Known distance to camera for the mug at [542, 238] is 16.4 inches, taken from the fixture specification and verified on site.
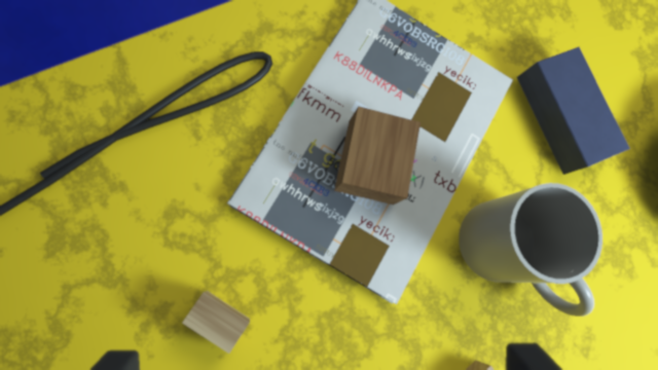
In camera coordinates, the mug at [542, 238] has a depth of 16.4 inches.
